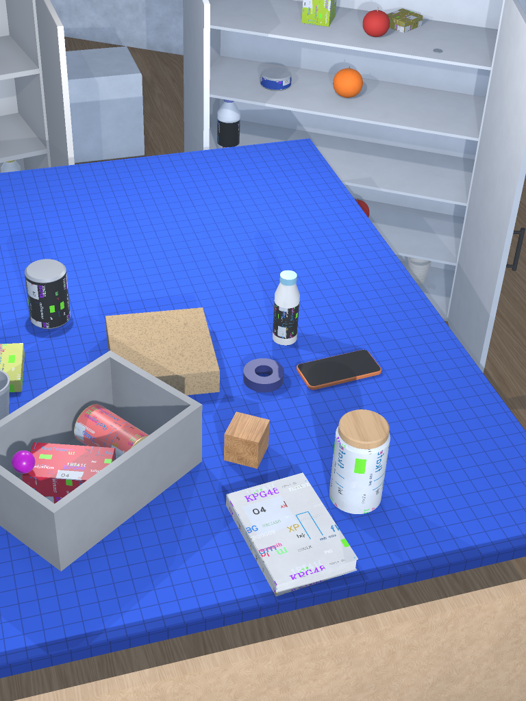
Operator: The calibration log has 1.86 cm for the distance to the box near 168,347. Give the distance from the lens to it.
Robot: About 1.86 m, going by the photo. Is 1.86 cm a typo?
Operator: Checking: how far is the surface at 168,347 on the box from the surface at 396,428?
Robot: 0.42 m.
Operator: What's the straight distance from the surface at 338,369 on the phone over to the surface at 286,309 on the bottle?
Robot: 0.14 m.
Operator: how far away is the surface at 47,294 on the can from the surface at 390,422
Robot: 0.65 m.
